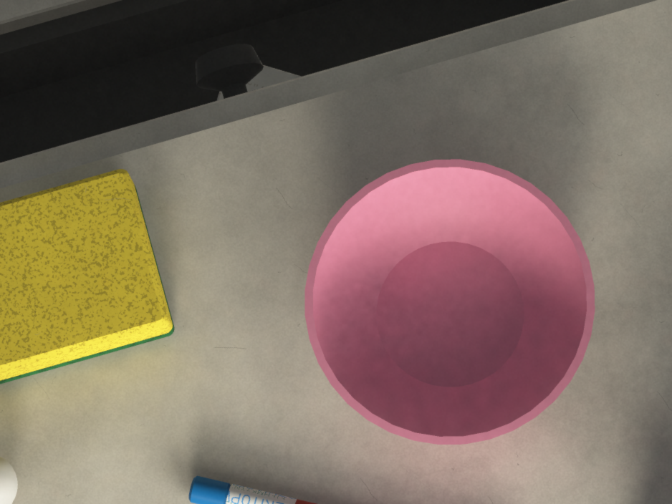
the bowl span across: 10.6cm
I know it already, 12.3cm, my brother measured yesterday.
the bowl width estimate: 12.3cm
